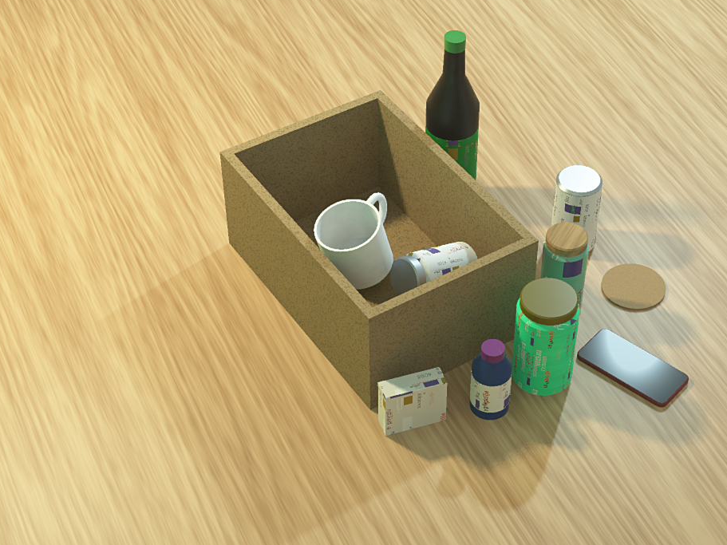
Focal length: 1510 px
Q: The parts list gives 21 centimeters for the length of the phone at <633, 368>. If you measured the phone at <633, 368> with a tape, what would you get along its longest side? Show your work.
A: True span = 21.0 cm (as stated)
No estimate is needed, so the answer is 21.0 cm.
